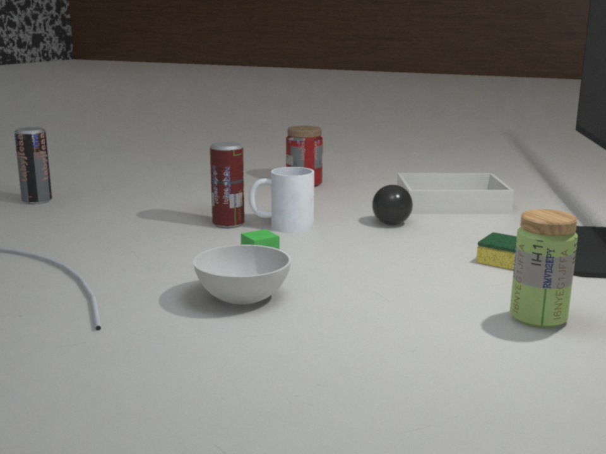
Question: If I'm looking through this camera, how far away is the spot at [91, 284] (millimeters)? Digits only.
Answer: 933

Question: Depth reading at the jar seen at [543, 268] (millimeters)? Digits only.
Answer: 786

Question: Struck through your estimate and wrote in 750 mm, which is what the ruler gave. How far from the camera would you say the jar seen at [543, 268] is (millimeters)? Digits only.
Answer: 750

